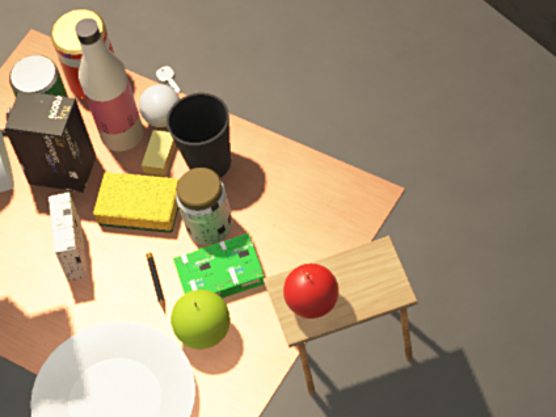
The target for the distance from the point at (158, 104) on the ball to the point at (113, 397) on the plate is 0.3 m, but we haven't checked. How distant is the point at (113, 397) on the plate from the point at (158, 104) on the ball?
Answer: 0.41 m.
